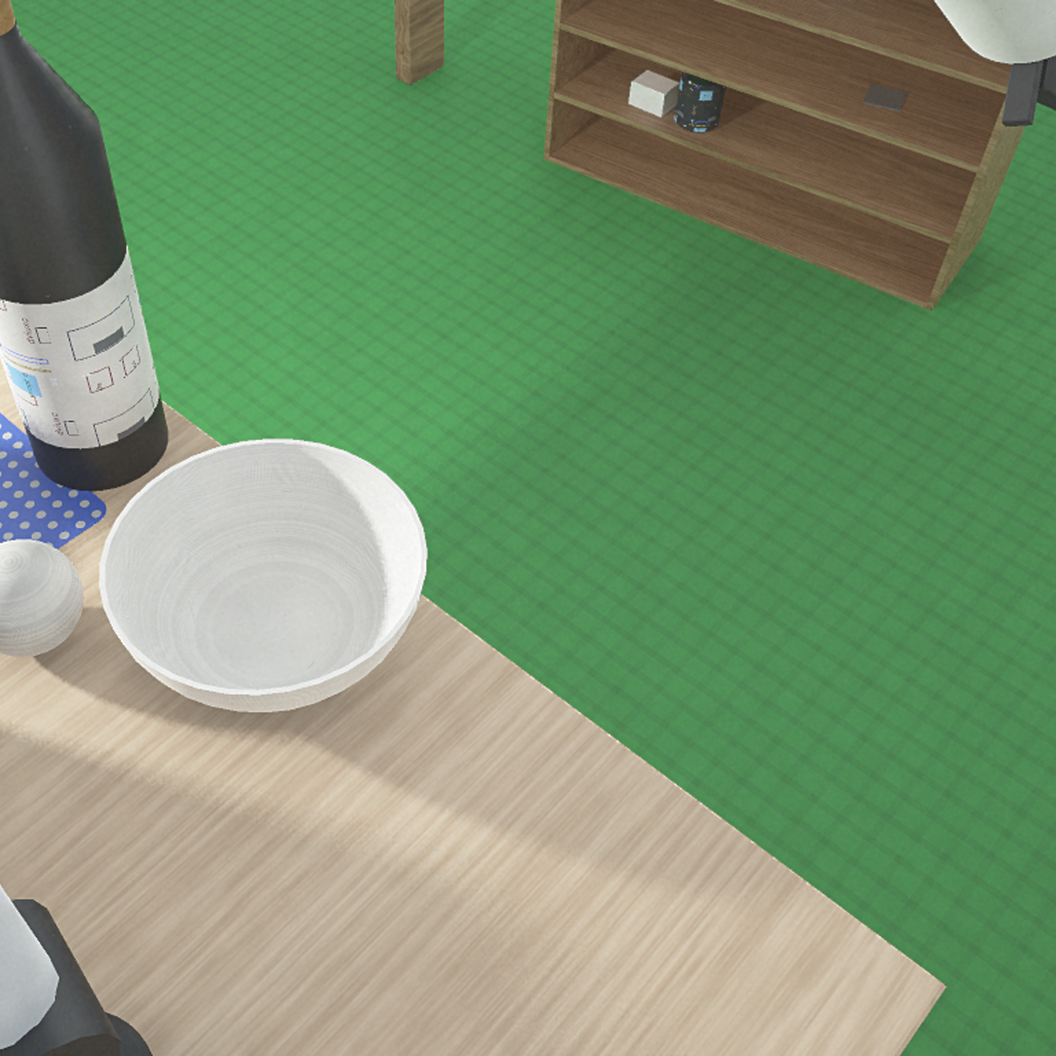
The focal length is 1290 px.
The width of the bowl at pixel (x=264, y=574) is 7 in.
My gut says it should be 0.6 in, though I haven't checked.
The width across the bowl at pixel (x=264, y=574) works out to 7 in.
